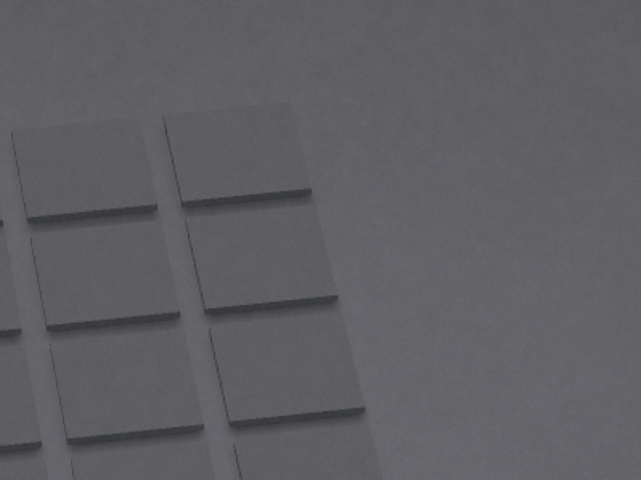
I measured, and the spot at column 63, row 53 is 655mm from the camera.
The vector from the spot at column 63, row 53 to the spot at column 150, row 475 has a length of 81mm.
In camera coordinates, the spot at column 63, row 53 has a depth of 655mm.
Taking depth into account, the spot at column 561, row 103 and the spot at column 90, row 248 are 68mm apart.
